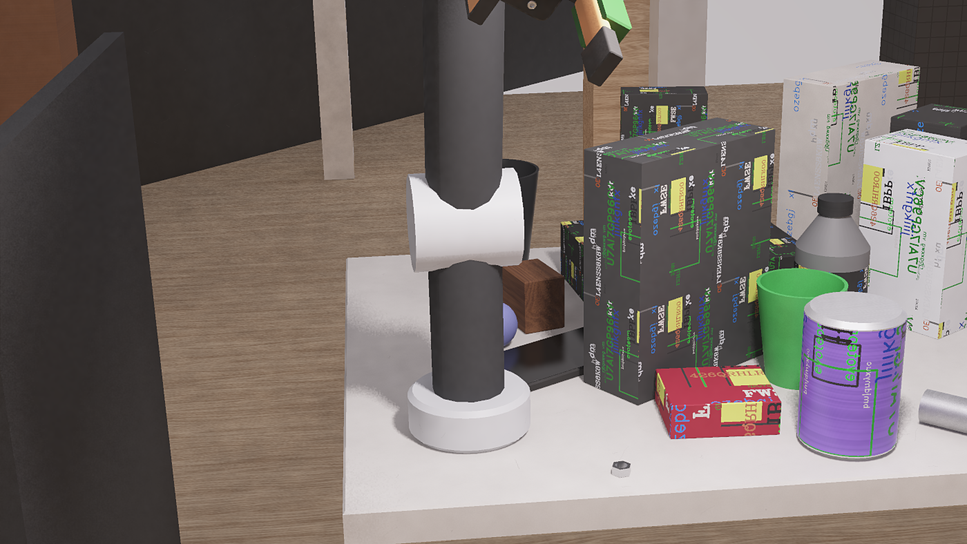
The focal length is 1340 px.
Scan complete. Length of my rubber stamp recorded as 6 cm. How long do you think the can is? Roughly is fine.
13 cm.

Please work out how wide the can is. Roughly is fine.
7 cm.

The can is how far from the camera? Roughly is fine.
97 cm.

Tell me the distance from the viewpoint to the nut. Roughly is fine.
98 cm.

